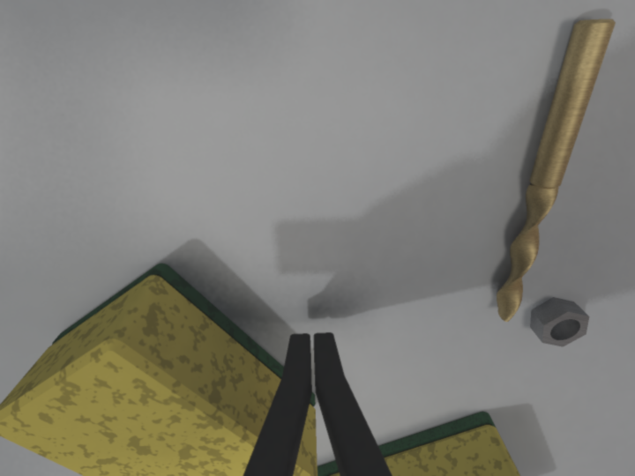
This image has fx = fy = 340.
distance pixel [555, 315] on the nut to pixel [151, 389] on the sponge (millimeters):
137
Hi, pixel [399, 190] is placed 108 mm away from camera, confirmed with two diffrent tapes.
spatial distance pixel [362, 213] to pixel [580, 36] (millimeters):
70
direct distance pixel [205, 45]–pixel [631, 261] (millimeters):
157
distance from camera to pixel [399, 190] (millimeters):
108
